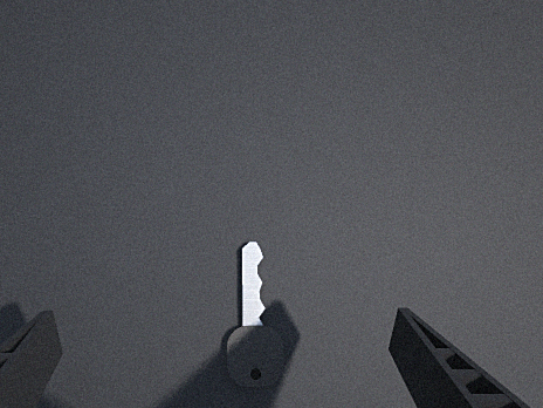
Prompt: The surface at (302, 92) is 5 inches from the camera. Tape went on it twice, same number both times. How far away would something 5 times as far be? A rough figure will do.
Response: Going by the figure you gave, it's 25 inches.

